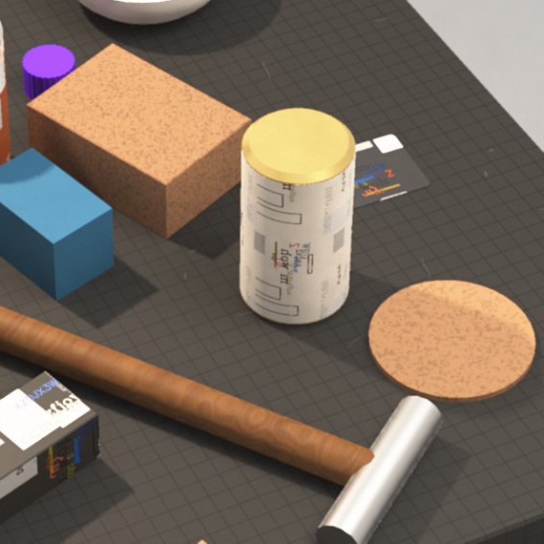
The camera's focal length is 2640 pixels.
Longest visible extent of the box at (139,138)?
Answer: around 13 centimetres
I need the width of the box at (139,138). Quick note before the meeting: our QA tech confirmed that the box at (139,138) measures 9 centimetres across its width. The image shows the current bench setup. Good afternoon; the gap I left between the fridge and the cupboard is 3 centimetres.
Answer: 9 centimetres
